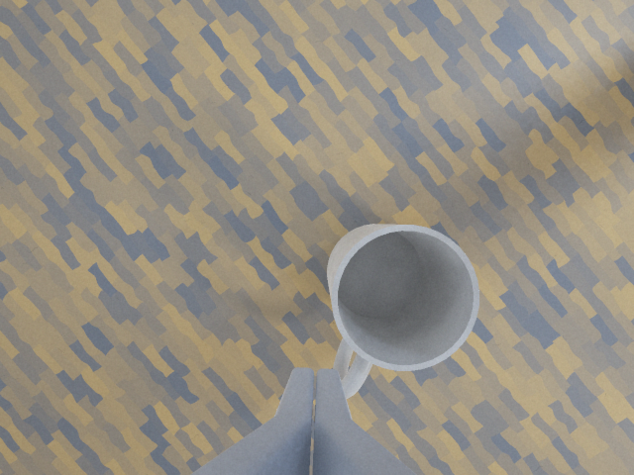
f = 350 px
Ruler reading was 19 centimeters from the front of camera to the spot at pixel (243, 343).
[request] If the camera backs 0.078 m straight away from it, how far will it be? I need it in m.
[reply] 0.268 m
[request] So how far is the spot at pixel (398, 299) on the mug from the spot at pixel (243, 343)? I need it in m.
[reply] 0.087 m
